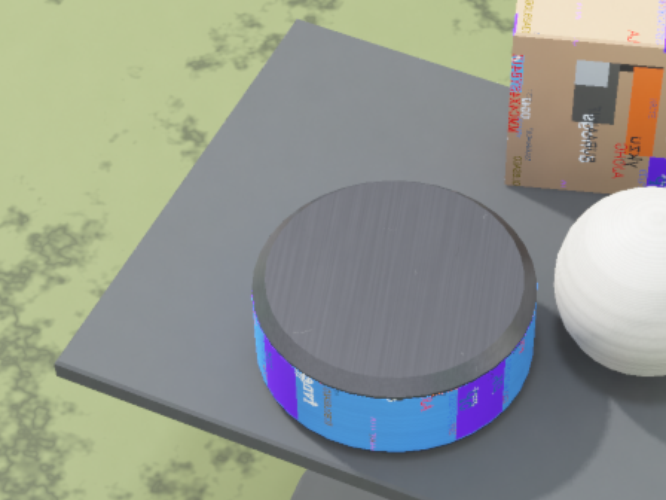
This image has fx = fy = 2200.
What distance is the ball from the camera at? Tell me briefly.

Its depth is about 0.633 metres.

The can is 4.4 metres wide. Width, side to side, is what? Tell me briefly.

It looks closer to 0.082 metres, so I'd double-check that 4.4 metres.

